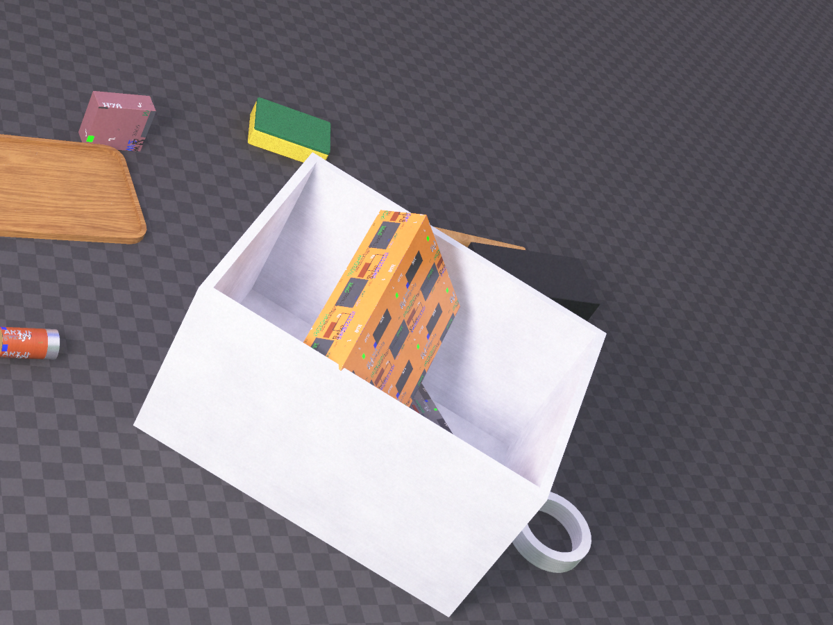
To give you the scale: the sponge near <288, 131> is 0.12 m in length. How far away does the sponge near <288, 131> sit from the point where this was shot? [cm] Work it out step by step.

Physical size ≈ 12.0 cm (given)
Endpoints: (250, 119), (329, 146)
Apparent size = √((329 − 250)² + (146 − 119)²) = 83 px
Focal length ≈ 1330 px
Depth = focal length × physical size / apparent size = 1330 × 12.0 / 83 = 192.3 cm
